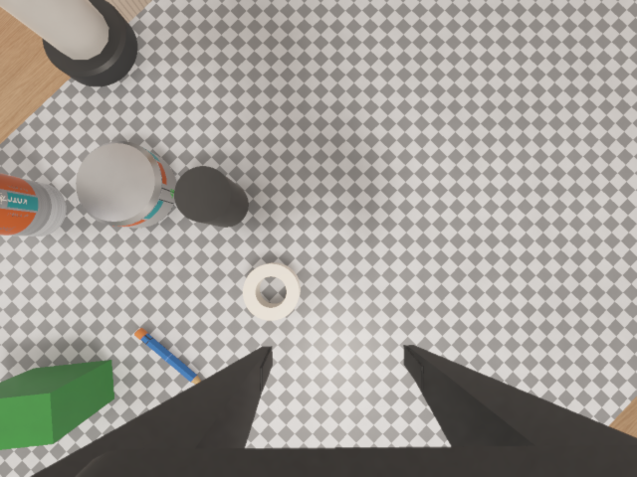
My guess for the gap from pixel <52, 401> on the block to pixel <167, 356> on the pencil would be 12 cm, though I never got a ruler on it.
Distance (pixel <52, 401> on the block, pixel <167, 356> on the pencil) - 8.5 cm.
